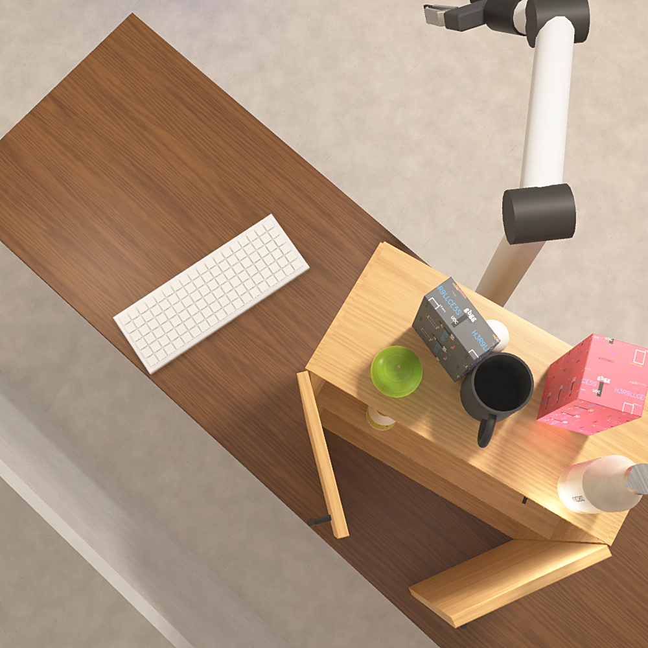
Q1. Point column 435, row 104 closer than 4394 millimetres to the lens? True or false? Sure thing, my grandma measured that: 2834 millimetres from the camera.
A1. true

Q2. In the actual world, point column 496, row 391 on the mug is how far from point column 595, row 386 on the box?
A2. 206 millimetres

